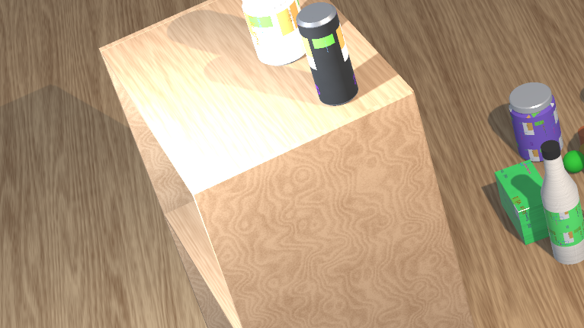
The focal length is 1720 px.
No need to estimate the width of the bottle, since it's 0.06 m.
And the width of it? 0.06 m.
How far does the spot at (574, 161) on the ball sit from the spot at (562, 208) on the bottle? 0.25 m.
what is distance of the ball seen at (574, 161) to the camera 3.06 m.
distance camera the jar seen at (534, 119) 3.07 m.
